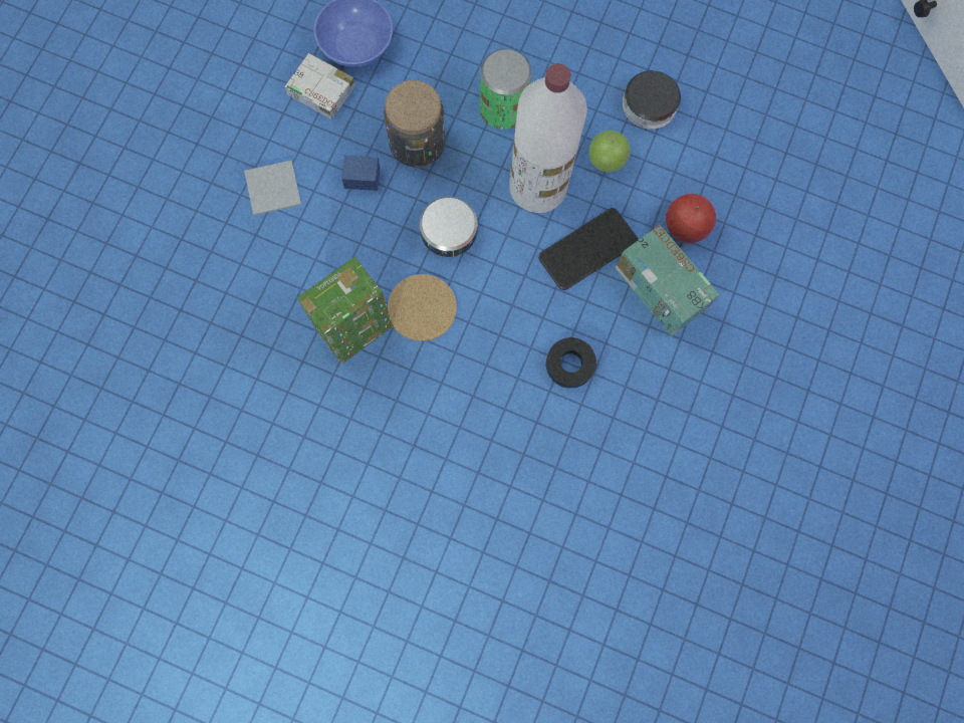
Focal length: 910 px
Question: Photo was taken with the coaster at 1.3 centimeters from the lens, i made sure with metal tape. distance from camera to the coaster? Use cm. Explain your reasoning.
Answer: 1.3 centimeters can't be right, so I'll go by the picture.
Physical span ≈ 9.9 cm
Endpoints: (398, 284), (445, 331)
Apparent span = sqrt((445 - 398)^2 + (331 - 284)^2) = 66 px
Distance = focal length * physical span / apparent span = 910 * 9.9 / 66 = 136.5 cm
